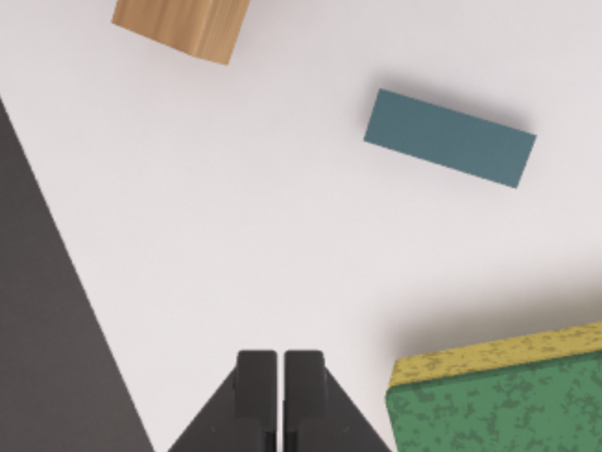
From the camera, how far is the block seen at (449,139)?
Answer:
9.1 inches
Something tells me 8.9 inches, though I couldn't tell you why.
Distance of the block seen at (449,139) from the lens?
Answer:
9.1 inches
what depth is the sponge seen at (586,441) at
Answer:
8.2 inches
